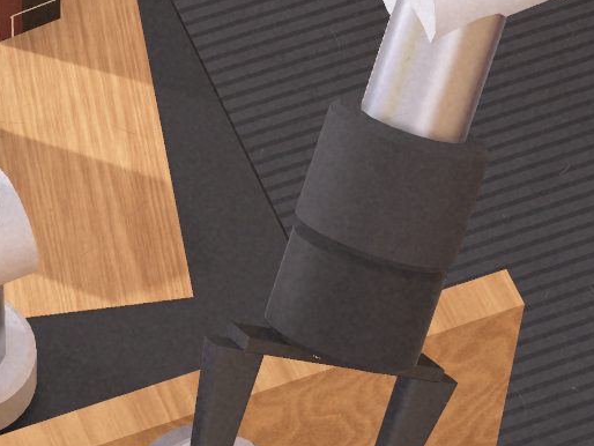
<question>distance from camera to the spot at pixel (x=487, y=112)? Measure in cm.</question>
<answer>274 cm</answer>
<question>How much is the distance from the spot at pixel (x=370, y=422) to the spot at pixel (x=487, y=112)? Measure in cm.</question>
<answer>116 cm</answer>
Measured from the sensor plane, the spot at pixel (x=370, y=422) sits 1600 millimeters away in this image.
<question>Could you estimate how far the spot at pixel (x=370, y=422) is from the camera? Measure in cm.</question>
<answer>160 cm</answer>
